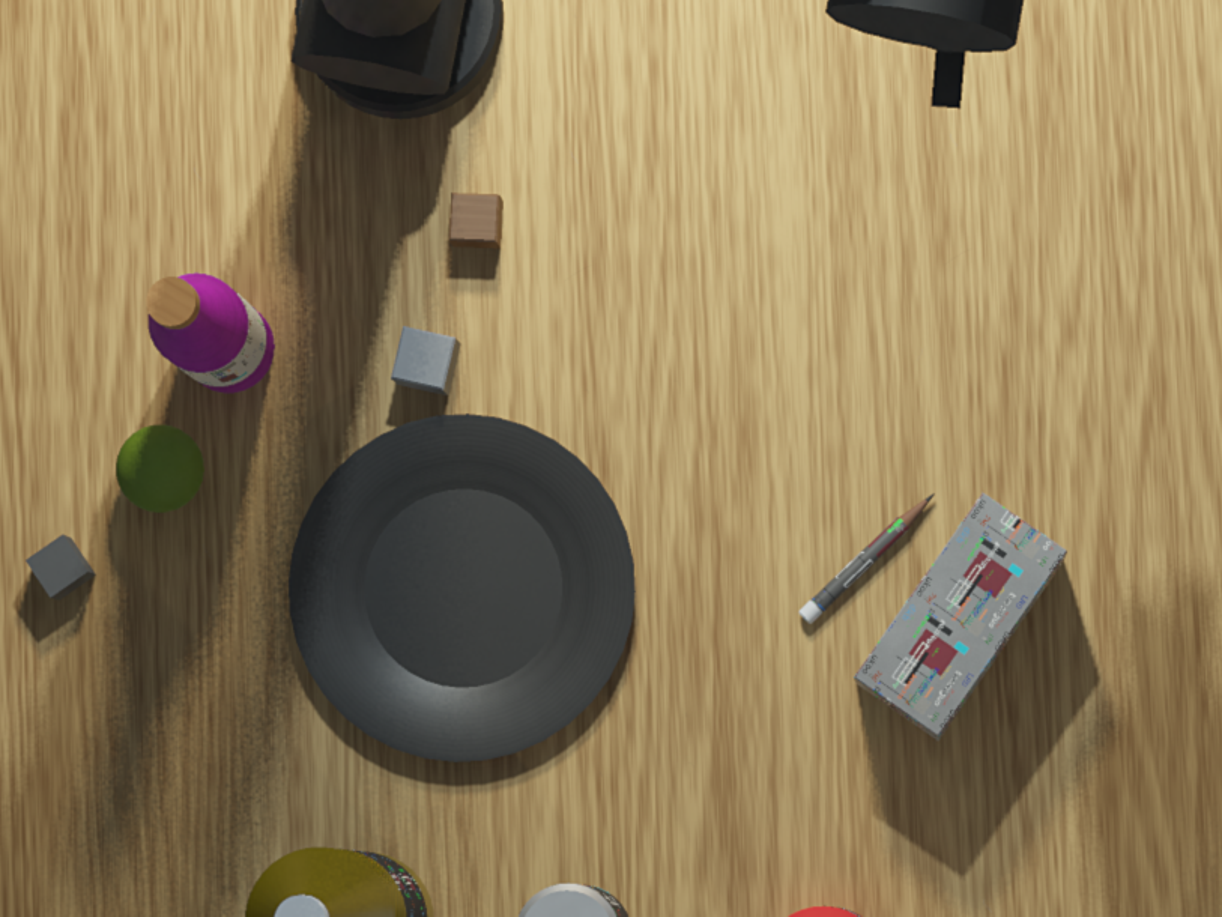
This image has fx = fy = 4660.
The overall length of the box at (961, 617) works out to 14 cm.
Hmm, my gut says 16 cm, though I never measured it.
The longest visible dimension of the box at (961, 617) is 14 cm.
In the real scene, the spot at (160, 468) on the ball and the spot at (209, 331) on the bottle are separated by 15 cm, point to point.
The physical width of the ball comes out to 6 cm.
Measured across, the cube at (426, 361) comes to 4 cm.
